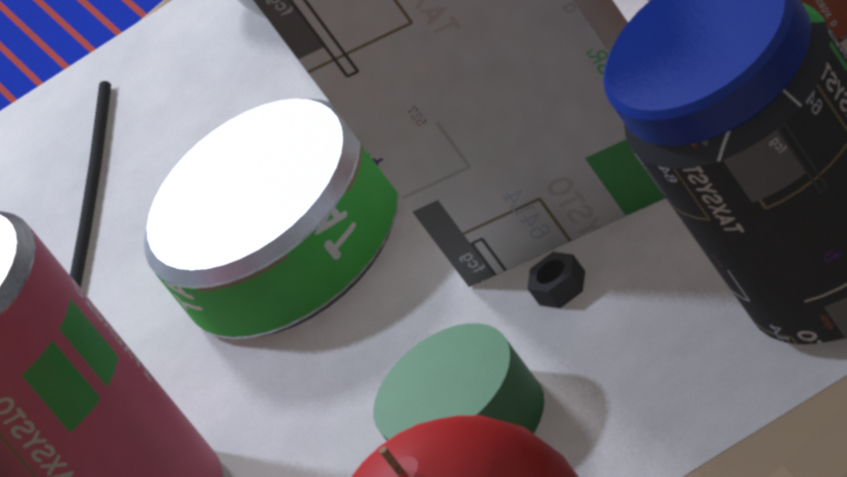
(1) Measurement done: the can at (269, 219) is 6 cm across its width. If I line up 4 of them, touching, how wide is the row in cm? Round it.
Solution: 24 cm
